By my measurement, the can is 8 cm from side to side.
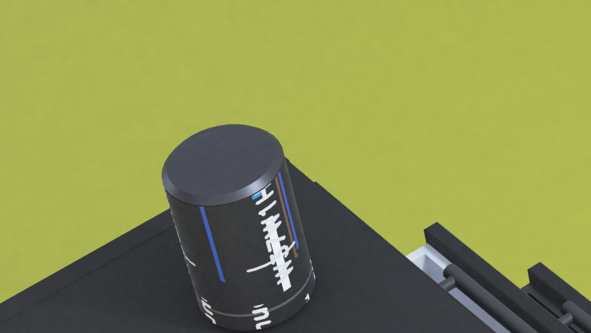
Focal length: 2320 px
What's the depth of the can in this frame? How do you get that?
True size ≈ 8.0 cm (your figure)
Edges: (180, 242), (298, 213)
Apparent size = √((298 − 180)² + (242 − 213)²) = 122 px
Depth = focal length × true size / apparent size = 2320 × 8.0 / 122 = 152.1 cm
